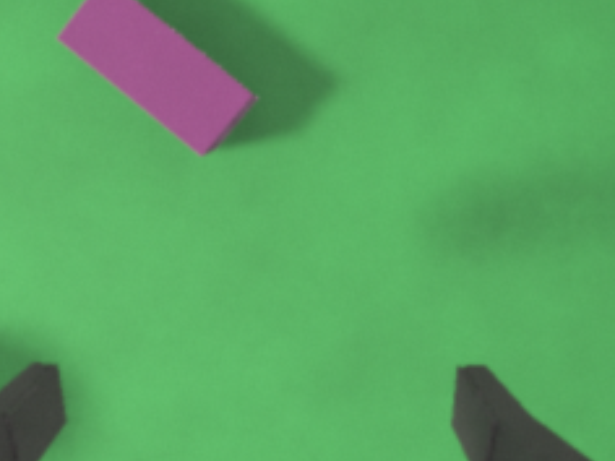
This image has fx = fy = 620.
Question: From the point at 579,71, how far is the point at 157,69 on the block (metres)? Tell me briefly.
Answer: Estimated: 0.178 m.

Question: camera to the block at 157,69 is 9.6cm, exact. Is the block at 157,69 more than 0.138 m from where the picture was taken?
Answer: No.

